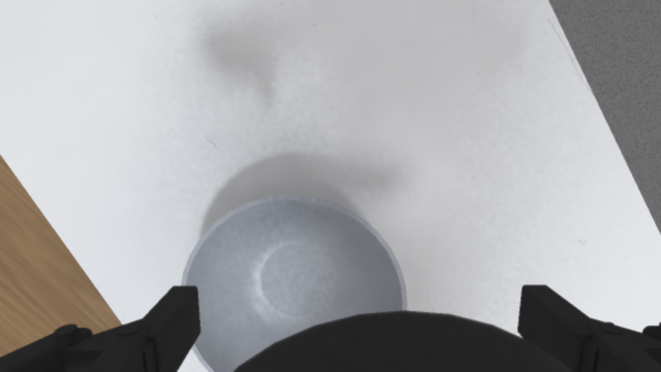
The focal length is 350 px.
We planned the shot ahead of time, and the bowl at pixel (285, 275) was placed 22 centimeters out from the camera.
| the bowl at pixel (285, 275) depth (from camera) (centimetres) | 22 |
